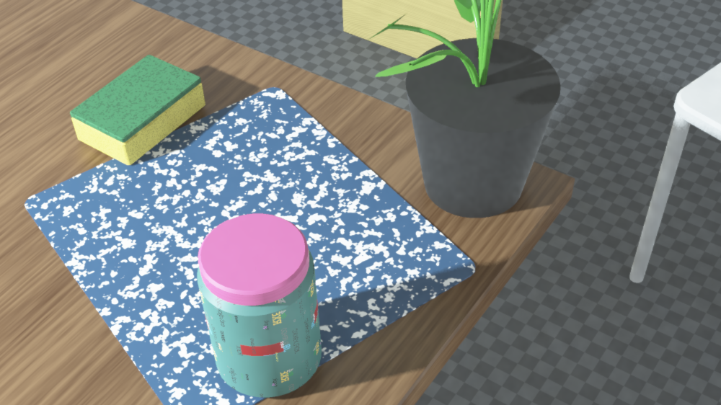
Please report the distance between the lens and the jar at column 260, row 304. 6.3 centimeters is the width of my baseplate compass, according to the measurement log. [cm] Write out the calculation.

True span: about 7.8 cm
Edges: (204, 310), (316, 300)
Span in pixels = sqrt((316 - 204)^2 + (310 - 300)^2) = 112 px
Focal length: about 960 px
Depth = focal length * true span / span in pixels = 960 * 7.8 / 112 = 66.9 cm
